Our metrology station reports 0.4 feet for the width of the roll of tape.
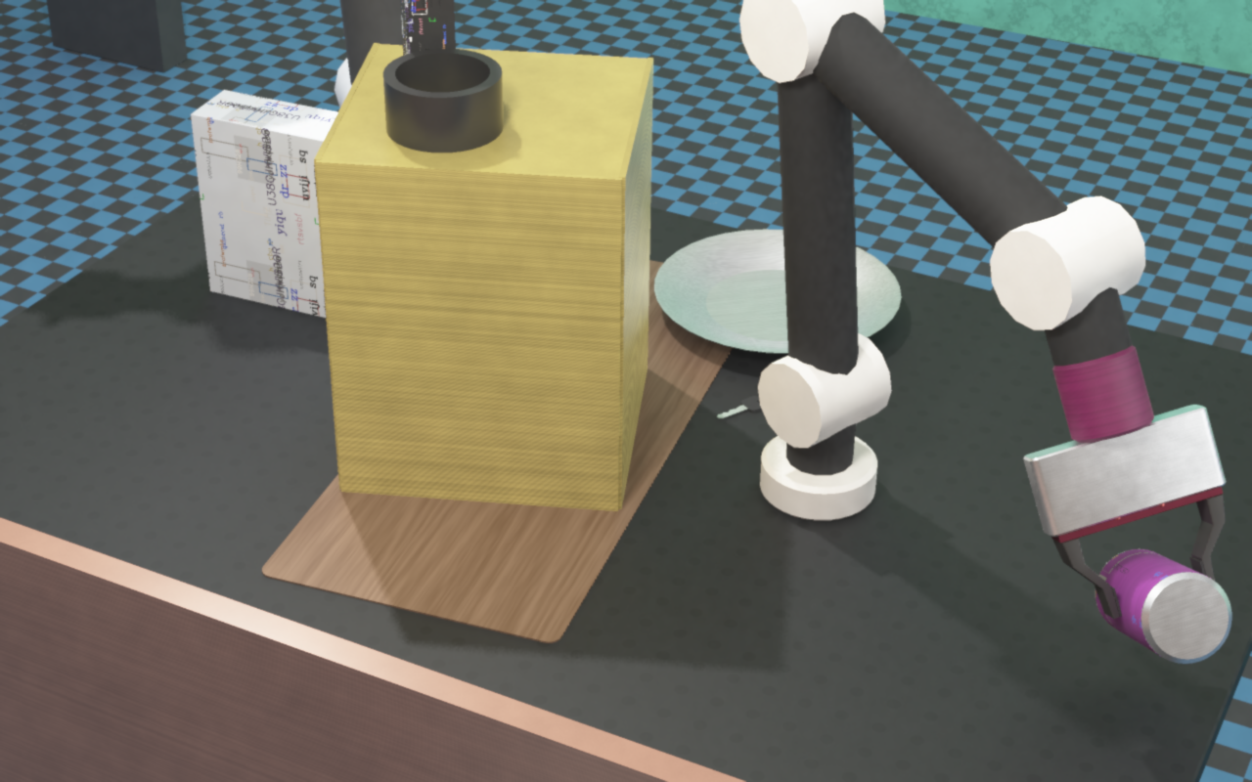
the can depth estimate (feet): 6.5
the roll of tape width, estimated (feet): 0.4
